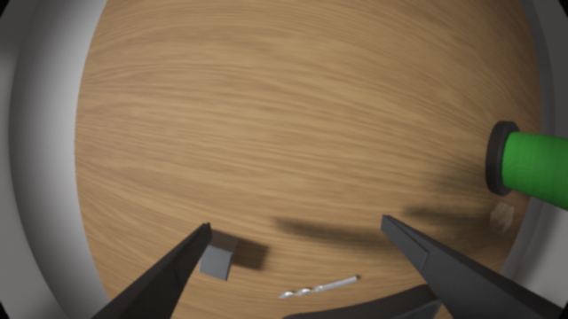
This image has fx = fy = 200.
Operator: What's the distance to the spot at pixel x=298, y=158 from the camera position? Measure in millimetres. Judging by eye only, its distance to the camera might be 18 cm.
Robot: Somewhere near 131 mm.
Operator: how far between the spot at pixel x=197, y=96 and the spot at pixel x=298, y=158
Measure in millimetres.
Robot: Around 82 mm.
